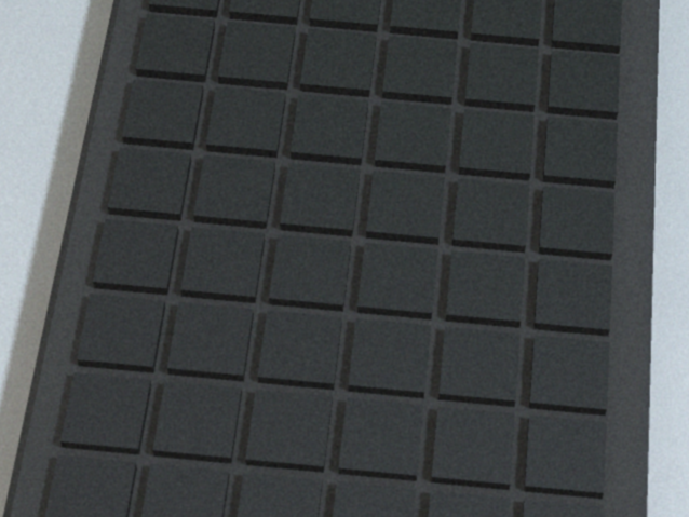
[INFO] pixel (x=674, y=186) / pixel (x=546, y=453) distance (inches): 3.4
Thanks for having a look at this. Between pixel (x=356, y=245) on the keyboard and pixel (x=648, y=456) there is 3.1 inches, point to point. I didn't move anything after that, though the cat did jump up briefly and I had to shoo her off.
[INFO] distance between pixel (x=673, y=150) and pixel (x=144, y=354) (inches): 5.4
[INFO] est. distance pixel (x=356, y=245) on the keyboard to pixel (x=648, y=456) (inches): 3.1
